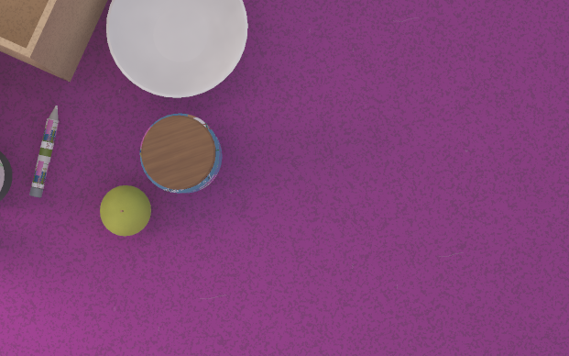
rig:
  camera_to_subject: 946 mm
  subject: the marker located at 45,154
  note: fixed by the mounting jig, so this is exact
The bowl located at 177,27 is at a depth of 960 mm.
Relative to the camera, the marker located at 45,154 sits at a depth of 946 mm.
